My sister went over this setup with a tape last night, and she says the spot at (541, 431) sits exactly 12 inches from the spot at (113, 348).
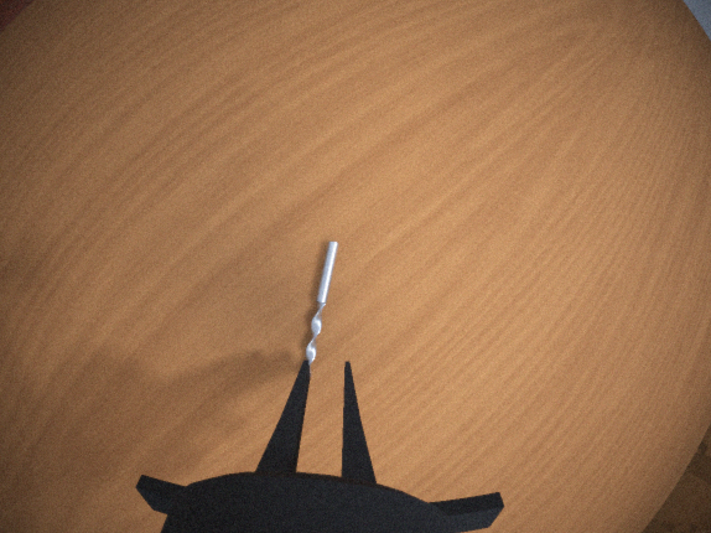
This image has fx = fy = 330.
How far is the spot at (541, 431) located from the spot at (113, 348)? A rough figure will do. 12 inches
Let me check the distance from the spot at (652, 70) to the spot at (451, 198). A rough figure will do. 16 inches
